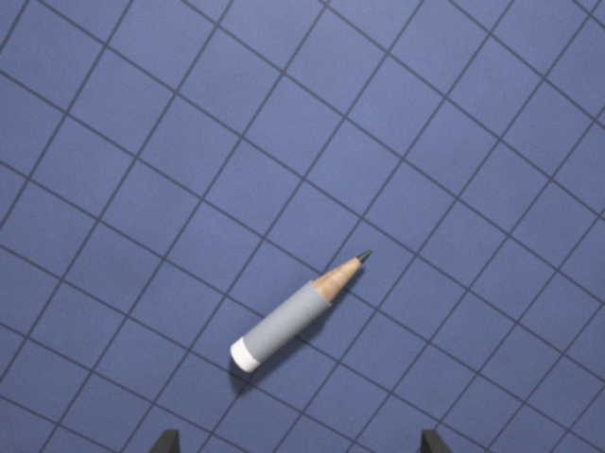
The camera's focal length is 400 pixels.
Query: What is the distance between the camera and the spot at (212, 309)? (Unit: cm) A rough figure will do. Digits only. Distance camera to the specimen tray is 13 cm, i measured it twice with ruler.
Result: 22
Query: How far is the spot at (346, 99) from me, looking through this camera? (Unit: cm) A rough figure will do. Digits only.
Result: 21
